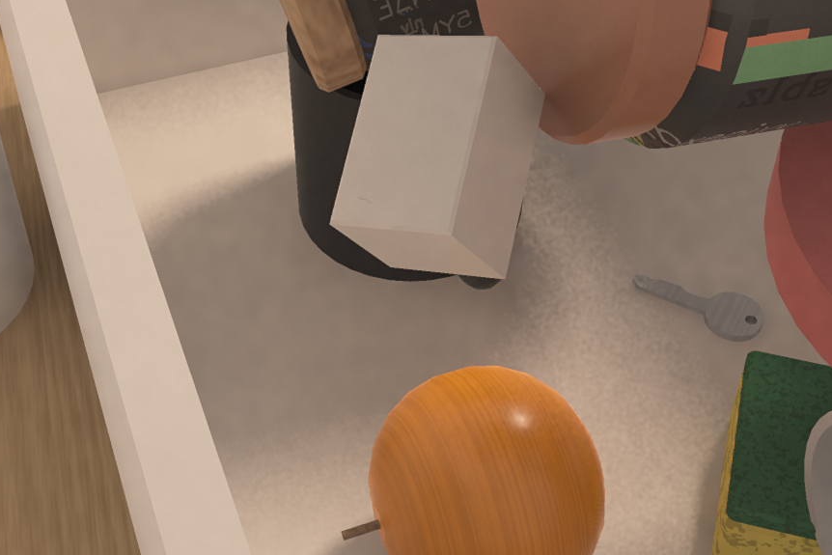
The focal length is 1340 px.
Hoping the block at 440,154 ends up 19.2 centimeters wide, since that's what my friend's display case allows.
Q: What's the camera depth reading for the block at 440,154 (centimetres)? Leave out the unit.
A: 24.8
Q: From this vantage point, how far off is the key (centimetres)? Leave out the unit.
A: 45.1
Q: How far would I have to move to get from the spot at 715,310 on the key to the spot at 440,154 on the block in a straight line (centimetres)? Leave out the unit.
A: 23
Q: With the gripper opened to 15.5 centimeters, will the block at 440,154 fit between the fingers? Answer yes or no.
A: Yes.
